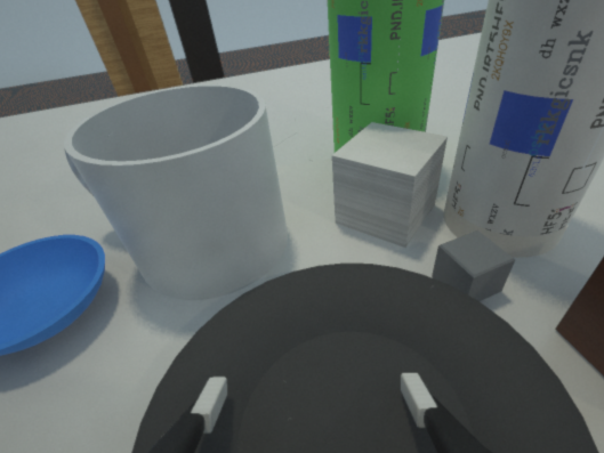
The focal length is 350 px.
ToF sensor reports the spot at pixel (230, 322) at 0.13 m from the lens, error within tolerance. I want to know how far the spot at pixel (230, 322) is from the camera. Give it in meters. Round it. 0.13 m
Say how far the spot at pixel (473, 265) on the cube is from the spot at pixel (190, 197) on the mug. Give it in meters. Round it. 0.11 m
